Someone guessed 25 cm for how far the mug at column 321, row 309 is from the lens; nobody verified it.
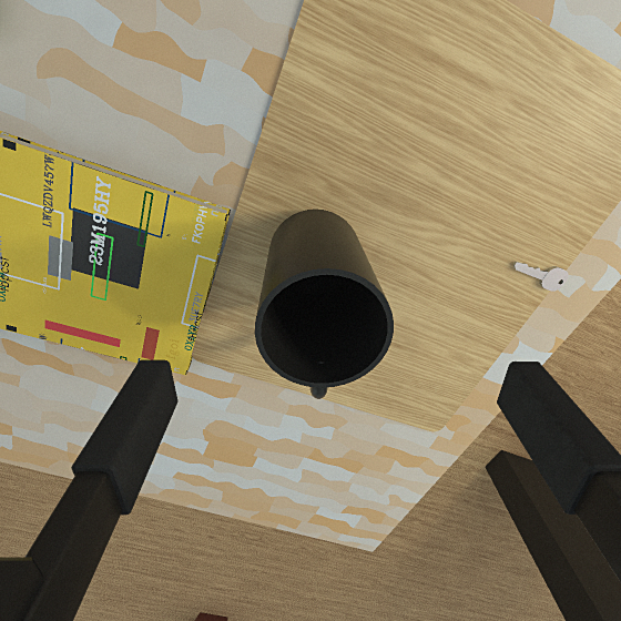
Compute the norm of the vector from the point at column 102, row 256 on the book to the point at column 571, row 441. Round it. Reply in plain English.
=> The straight-line distance between the point at column 102, row 256 on the book and the point at column 571, row 441 is 28 cm.
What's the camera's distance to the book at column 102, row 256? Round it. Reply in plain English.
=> The camera is separated from the book at column 102, row 256 by 26 cm.
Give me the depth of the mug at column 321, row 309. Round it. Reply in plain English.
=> The camera is separated from the mug at column 321, row 309 by 27 cm.
